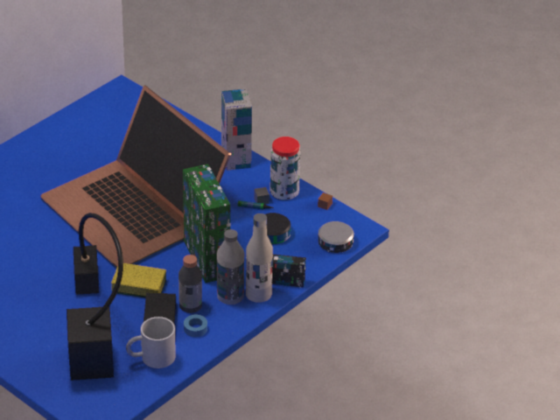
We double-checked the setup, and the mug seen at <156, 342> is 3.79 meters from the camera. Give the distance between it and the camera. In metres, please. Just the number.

3.79

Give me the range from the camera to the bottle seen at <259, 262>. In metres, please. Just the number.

3.93

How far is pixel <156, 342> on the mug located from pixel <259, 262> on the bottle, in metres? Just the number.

0.31

